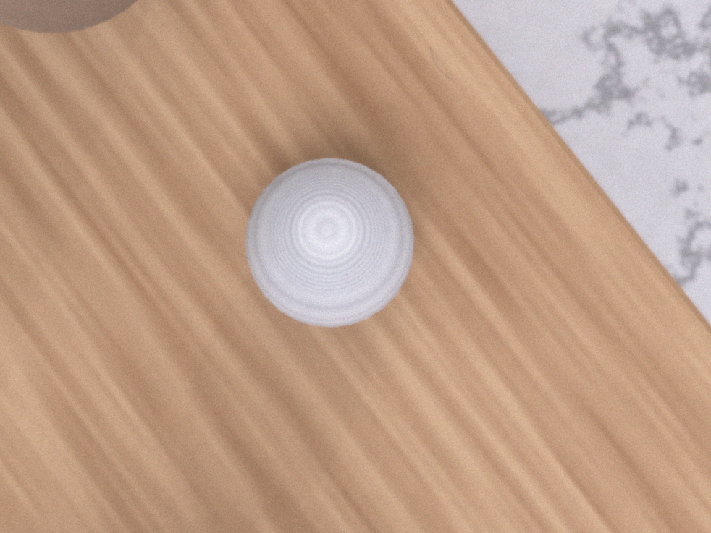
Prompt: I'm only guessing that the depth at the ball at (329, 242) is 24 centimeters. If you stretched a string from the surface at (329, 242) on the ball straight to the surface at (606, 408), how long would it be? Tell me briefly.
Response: Somewhere around 8.6 centimeters.

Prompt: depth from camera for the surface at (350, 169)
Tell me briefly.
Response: That's 33.9 centimeters.

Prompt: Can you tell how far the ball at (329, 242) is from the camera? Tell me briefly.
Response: I'd say 32.9 centimeters.

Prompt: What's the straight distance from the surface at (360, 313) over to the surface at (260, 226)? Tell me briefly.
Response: My estimate is 3 centimeters.

